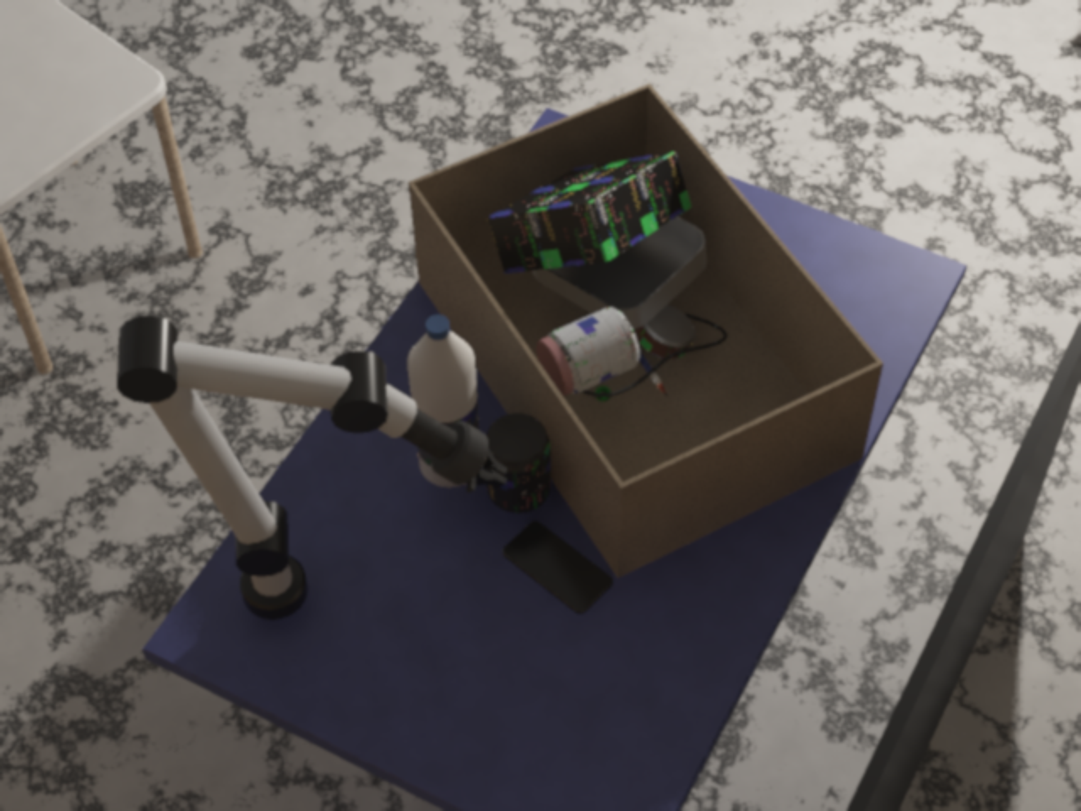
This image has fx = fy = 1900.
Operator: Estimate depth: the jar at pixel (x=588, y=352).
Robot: 2.54 m
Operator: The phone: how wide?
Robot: 0.07 m
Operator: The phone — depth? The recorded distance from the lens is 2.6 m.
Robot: 2.6 m
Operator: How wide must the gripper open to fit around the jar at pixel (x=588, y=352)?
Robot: 0.09 m
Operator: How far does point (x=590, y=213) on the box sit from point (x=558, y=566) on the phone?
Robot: 0.49 m
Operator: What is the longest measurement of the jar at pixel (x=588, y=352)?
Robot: 0.13 m
